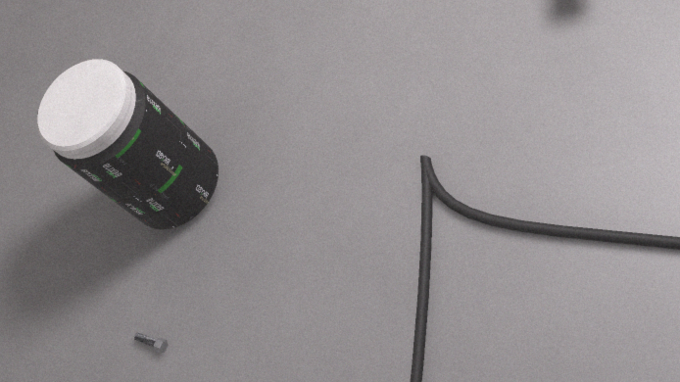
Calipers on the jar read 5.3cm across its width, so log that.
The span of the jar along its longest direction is 10.7cm.
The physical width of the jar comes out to 5.3cm.
